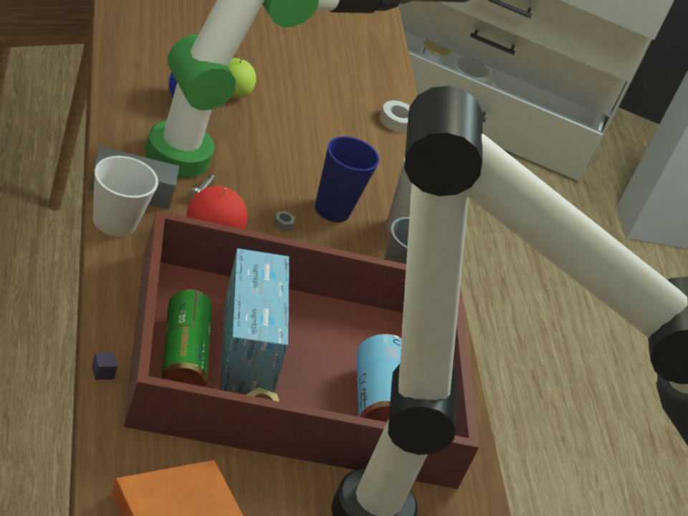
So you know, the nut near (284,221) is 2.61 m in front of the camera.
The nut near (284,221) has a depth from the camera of 2.61 m.
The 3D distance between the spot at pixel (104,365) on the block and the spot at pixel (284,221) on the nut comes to 0.51 m.
